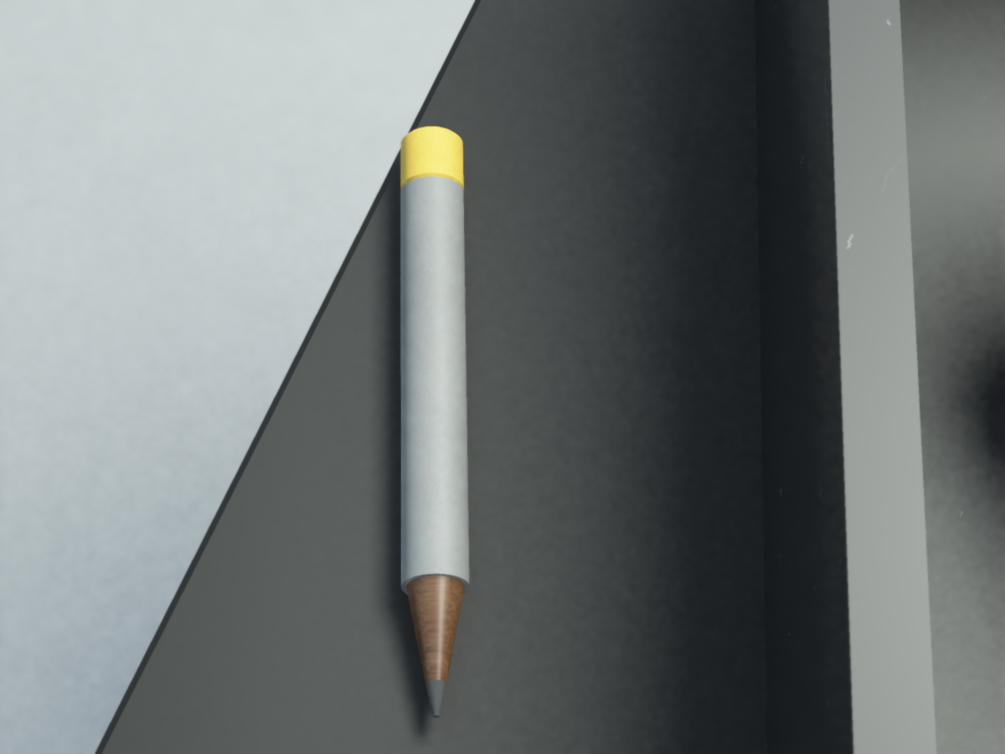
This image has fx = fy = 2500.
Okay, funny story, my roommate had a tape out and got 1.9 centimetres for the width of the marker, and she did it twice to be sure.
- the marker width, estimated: 1.9 centimetres.
